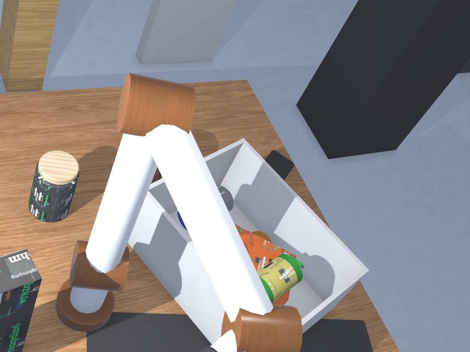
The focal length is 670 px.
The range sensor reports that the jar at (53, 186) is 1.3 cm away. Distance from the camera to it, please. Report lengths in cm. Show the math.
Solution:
1.3 cm can't be right, so I'll go by the picture.
True size ≈ 8.1 cm
Edges: (33, 181), (74, 191)
Size in pixels = sqrt((74 - 33)^2 + (191 - 181)^2) = 42 px
Distance from the camera = focal length * true size / size in pixels = 670 * 8.1 / 42 = 129.2 cm
